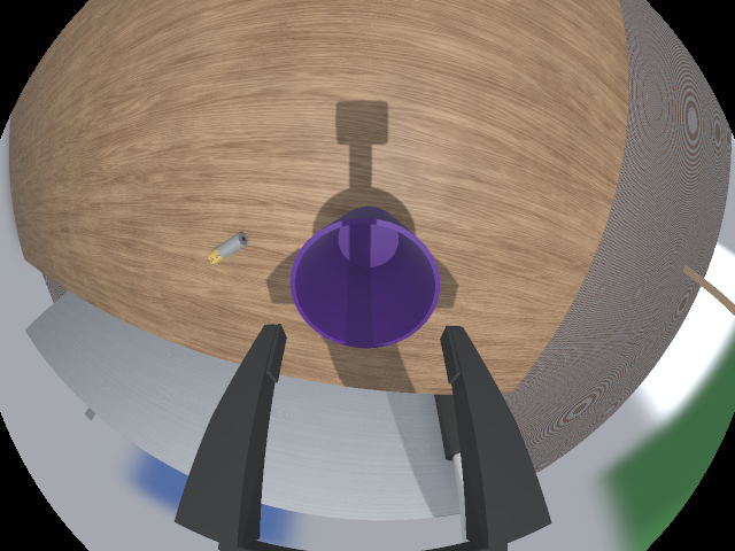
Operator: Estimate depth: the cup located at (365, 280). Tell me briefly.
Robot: Approximately 215 mm.
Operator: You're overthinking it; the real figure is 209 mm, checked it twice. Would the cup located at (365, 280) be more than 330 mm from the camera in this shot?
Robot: no
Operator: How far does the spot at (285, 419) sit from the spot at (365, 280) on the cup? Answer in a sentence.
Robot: I get 493 mm.
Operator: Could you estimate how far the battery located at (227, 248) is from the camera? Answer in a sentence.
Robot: The depth is 209 mm.
